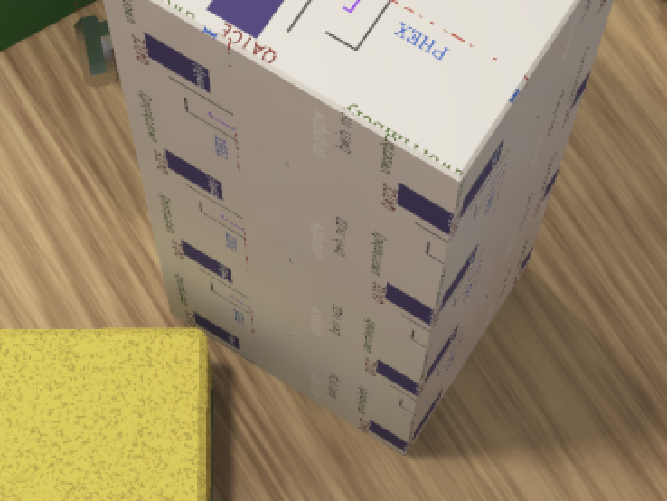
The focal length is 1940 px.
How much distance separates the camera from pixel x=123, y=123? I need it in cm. about 55.4 cm
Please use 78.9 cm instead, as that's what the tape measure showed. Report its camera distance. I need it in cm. 78.9 cm
